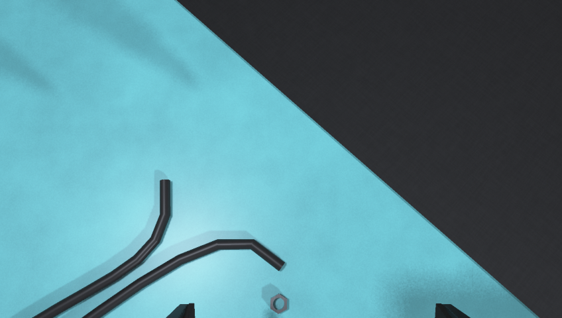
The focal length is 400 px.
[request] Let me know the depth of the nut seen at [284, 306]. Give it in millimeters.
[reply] roughly 229 mm
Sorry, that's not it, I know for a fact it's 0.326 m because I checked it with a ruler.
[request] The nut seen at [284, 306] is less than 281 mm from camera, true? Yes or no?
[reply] no
